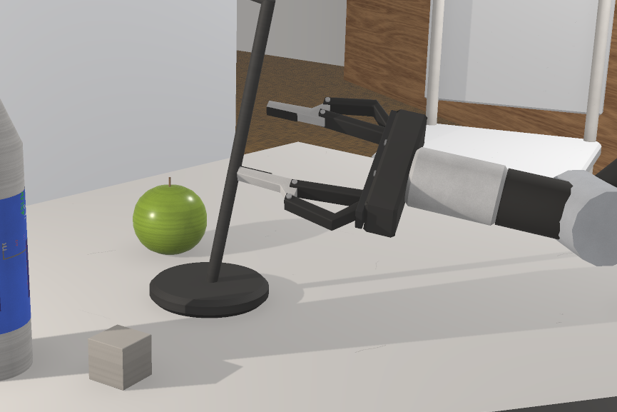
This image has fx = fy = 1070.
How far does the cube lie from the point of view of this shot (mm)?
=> The depth is 840 mm.
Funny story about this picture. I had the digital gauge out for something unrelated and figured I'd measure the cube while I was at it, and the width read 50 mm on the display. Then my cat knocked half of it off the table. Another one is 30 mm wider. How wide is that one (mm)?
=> That would be 80 mm.
